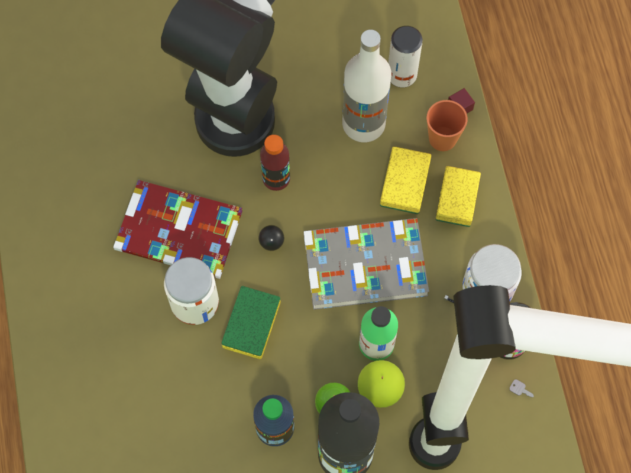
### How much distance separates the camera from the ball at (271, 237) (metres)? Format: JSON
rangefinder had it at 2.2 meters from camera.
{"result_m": 2.2}

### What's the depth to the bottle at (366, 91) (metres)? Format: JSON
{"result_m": 2.1}

